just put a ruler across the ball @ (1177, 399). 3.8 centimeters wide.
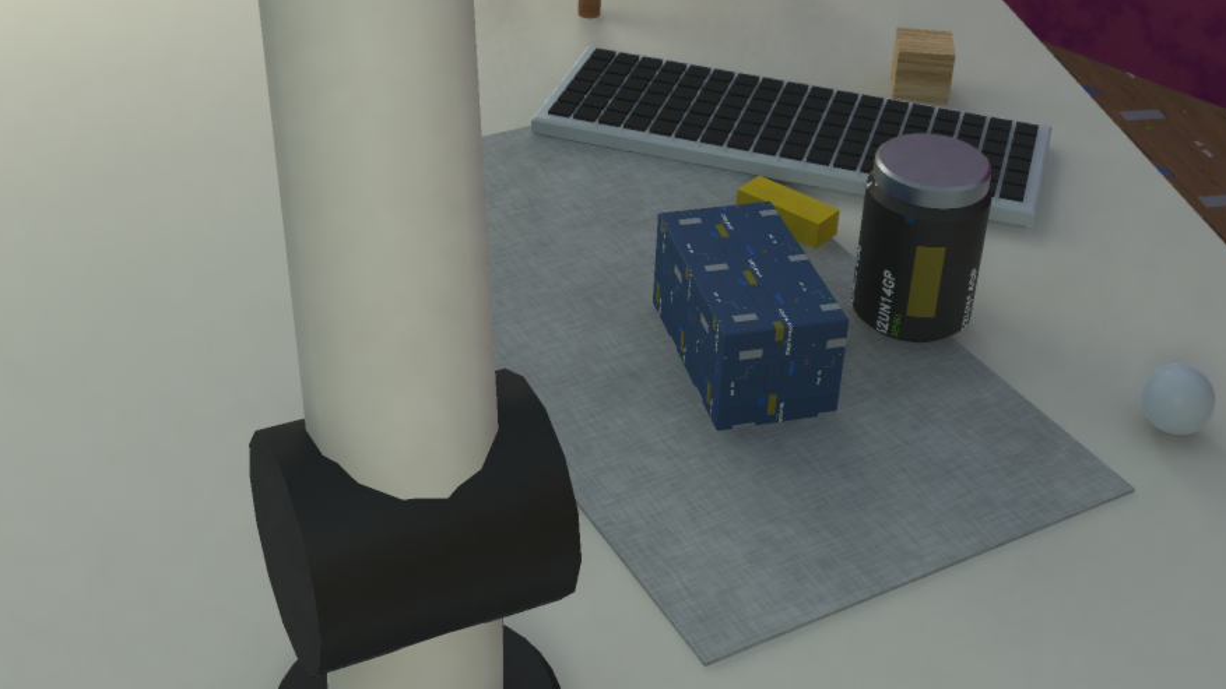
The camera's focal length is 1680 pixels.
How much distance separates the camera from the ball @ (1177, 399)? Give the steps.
Actual size ≈ 3.8 cm (from the question)
Opposite edges: (1141, 399), (1214, 399)
Size in pixels = 1214 - 1141 = 73 px
Distance = focal length · actual size / size in pixels = 1680 · 3.8 / 73 = 87.5 cm
